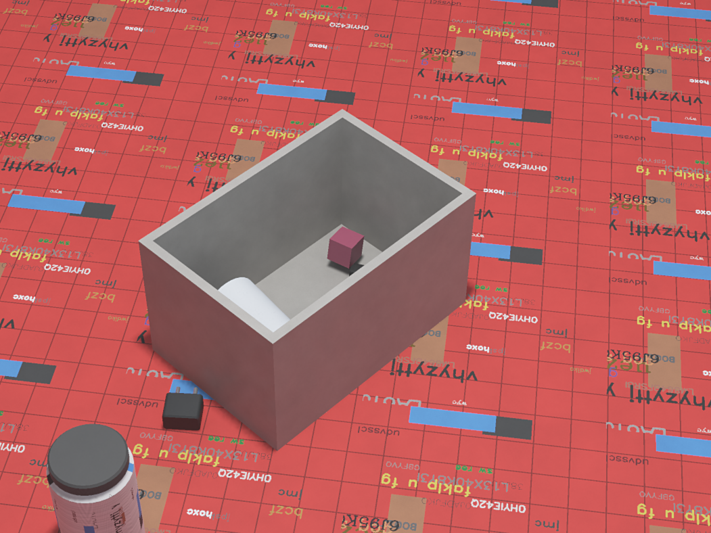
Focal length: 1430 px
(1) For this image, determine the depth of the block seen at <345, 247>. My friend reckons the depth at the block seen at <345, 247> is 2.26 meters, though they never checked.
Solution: 1.65 meters
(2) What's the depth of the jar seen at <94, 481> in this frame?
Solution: 1.29 meters
